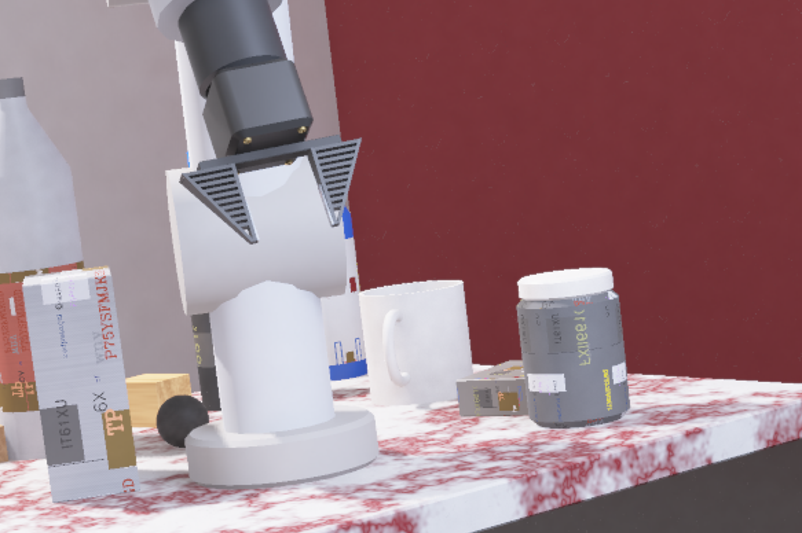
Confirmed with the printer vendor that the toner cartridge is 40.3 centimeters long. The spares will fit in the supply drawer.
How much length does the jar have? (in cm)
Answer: 12 centimetres
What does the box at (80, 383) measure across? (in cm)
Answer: 6 centimetres
